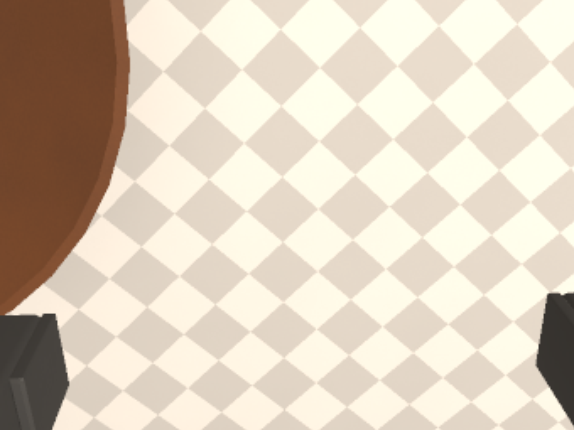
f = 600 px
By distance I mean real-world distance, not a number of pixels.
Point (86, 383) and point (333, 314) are 0.084m apart.
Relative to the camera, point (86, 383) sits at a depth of 0.201m.
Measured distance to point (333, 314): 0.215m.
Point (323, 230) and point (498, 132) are 0.064m apart.
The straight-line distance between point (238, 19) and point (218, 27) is 0.006m.
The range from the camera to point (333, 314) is 0.215m.
